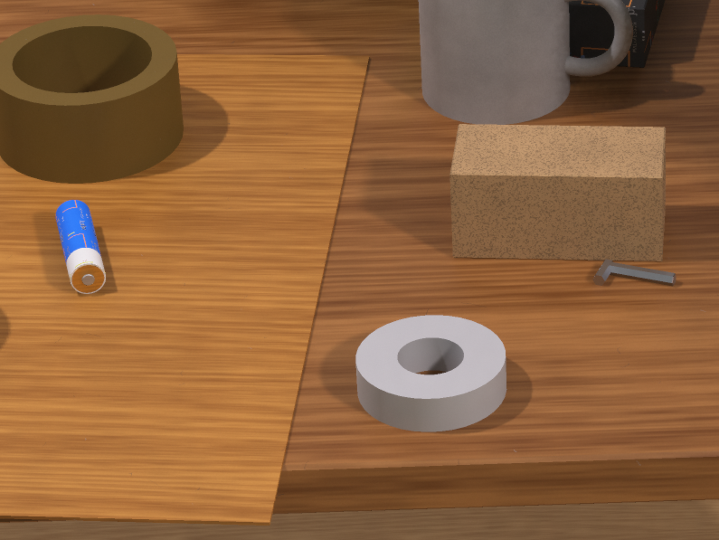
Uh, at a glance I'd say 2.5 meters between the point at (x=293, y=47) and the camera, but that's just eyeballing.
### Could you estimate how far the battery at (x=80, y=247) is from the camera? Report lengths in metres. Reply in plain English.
It's 1.63 meters away.

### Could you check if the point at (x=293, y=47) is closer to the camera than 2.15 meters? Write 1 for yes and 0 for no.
1

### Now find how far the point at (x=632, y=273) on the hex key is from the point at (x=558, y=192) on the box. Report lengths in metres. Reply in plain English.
The distance is about 0.06 meters.

